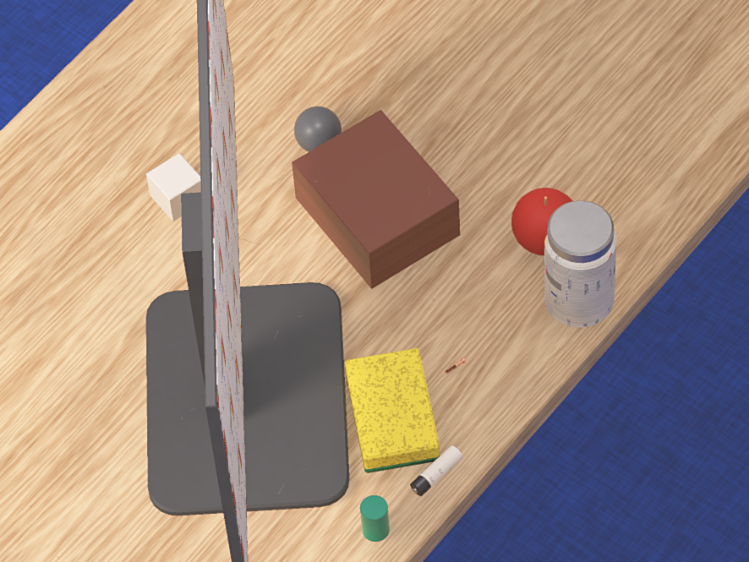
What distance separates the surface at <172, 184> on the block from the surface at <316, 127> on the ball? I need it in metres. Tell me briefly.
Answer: ~0.14 m
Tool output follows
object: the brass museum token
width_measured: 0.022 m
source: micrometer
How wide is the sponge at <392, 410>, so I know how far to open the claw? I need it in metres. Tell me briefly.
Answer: Roughly 0.06 m.
